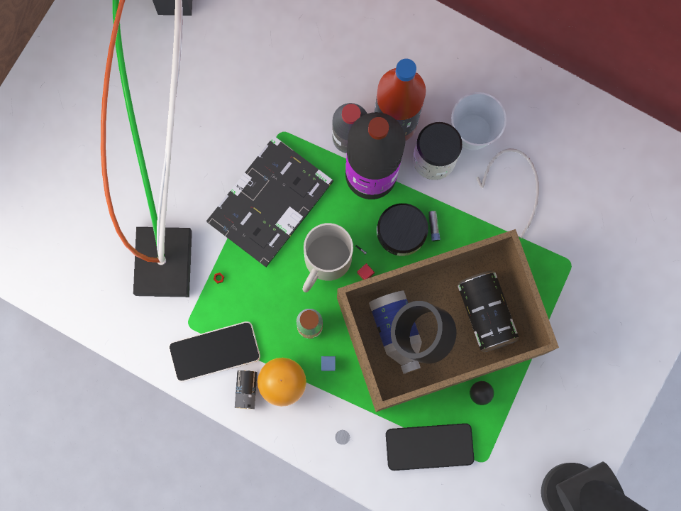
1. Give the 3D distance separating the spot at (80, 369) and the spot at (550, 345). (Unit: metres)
1.41 m
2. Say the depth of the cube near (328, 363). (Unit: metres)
2.09 m
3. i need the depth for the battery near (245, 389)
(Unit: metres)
2.07 m
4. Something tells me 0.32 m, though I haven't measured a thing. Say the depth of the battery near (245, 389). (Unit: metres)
2.07 m
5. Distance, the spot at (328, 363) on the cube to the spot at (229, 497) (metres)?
1.01 m
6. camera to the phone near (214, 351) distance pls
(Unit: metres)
2.1 m
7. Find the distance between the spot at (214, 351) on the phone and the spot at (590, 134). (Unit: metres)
0.74 m
